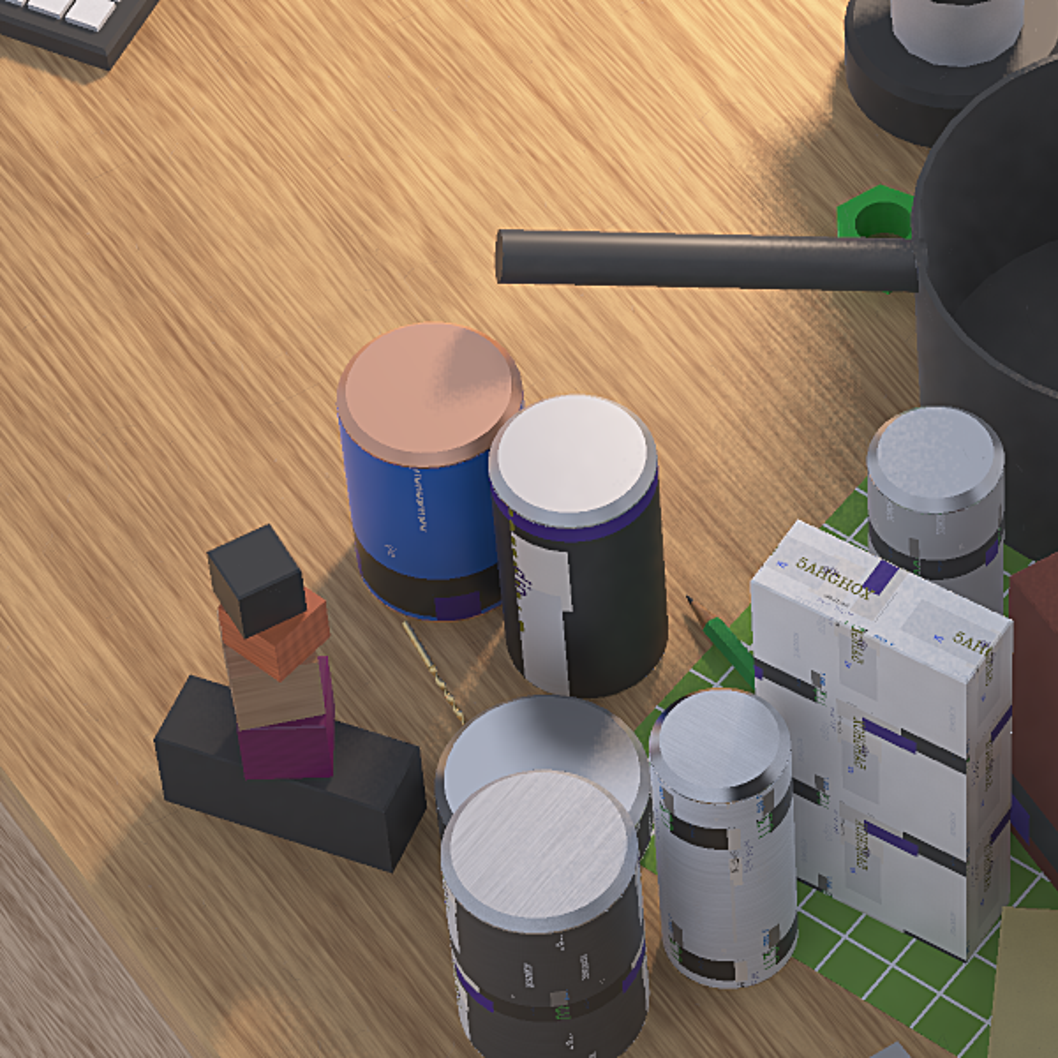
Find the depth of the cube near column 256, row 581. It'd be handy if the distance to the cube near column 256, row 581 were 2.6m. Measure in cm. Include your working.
True size ≈ 3.3 cm
Edge pixels: (218, 599), (295, 563)
Size in the image = √((295 - 218)² + (599 - 563)²) = 85 px
Focal length ≈ 6020 px
Distance = focal length · true size / size in the image = 6020 · 3.3 / 85 = 233.7 cm
